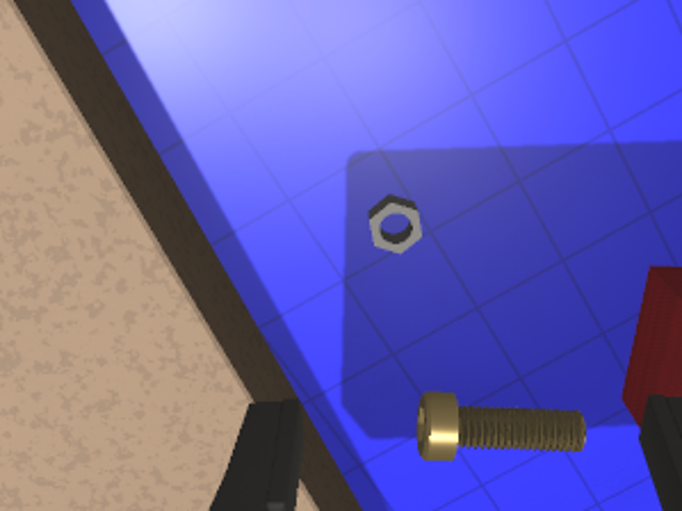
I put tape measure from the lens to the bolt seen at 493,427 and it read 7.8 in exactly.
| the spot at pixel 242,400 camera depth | 6.8 in |
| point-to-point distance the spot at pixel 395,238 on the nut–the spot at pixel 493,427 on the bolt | 2.2 in |
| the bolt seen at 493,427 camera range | 7.8 in |
